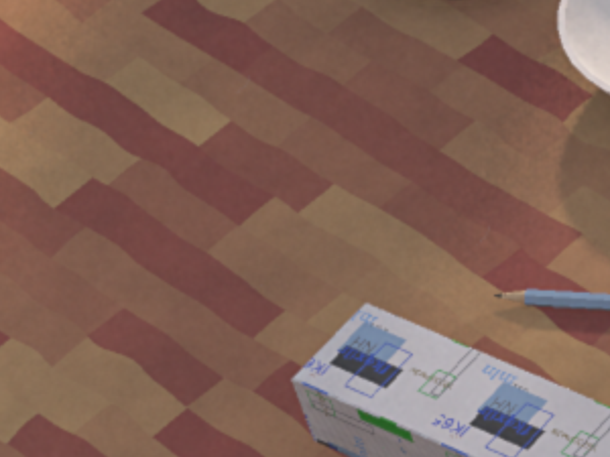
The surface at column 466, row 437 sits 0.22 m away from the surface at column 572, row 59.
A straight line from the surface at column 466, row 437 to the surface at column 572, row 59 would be 0.22 m long.
